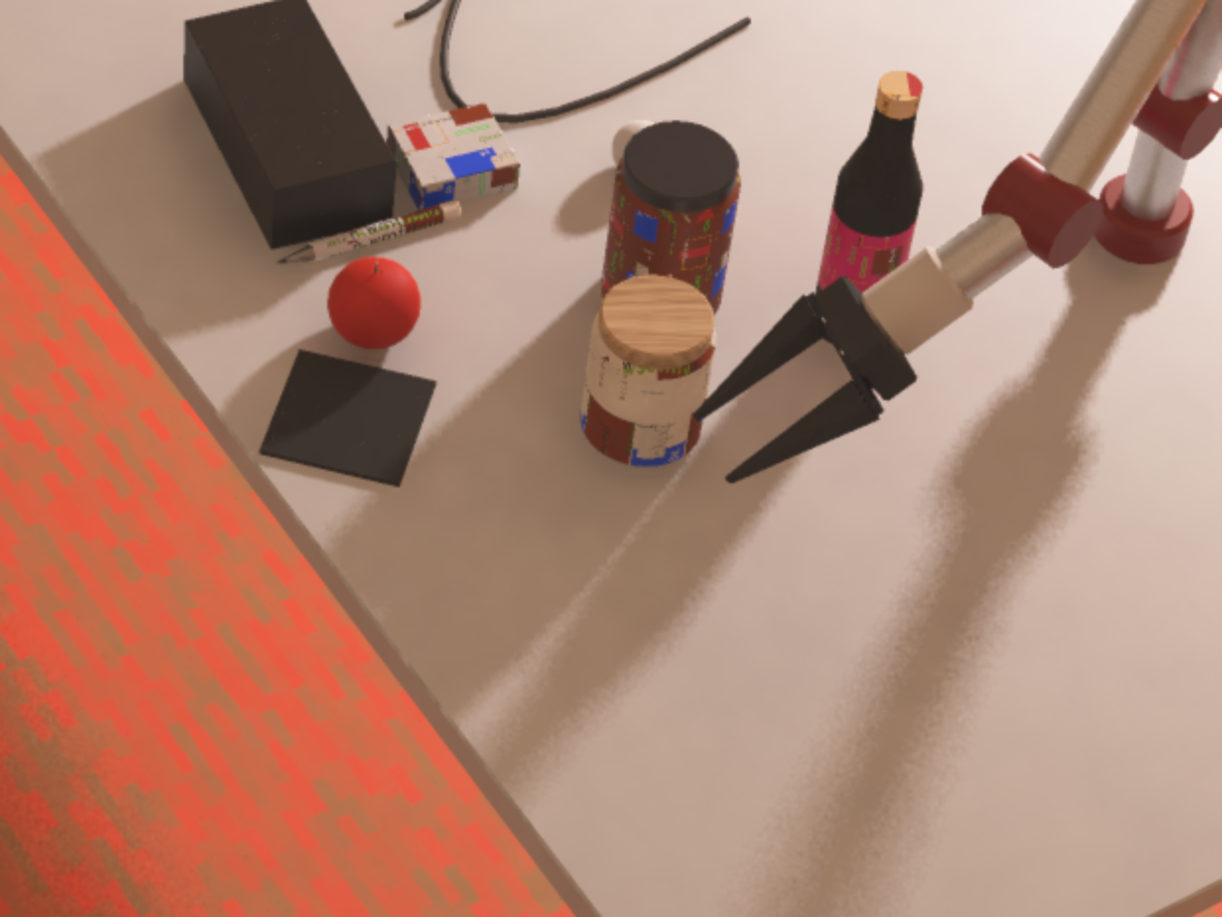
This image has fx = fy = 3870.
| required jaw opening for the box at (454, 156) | 0.3 feet |
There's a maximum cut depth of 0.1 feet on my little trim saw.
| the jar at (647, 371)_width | 0.3 feet |
